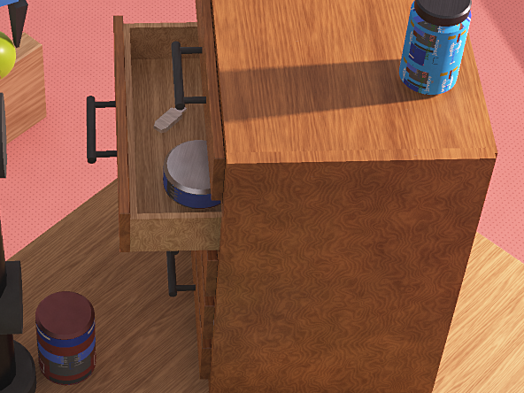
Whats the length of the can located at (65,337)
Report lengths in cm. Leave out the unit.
12
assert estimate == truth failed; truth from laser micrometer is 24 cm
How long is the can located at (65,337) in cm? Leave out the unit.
24
